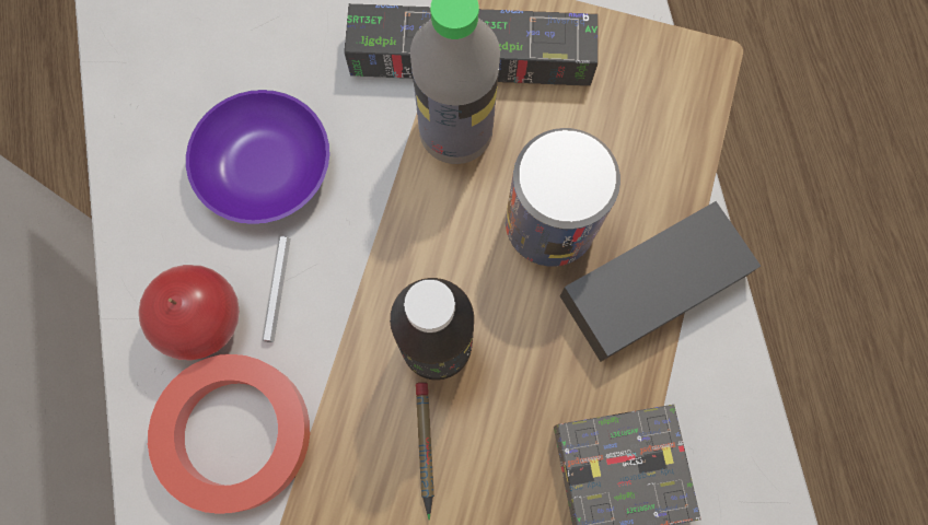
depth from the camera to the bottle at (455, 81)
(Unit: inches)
21.3 in.
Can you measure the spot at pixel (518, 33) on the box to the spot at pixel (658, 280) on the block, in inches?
9 in.
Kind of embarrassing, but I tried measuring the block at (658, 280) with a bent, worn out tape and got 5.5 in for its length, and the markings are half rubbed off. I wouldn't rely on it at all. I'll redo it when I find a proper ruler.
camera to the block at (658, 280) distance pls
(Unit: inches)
24.2 in.
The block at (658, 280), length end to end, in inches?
5.6 in.
